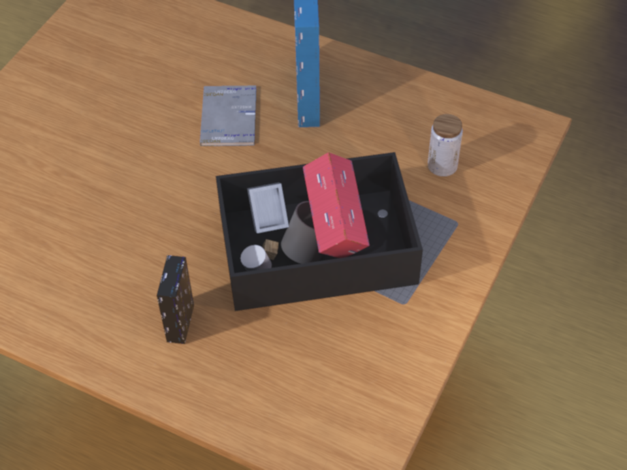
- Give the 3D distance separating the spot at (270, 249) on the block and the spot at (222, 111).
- ~0.44 m
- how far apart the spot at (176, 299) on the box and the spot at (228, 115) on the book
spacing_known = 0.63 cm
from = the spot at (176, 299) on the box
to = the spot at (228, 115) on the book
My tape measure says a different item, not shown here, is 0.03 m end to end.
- About 0.63 m, going by the photo. Is 0.63 cm a typo?
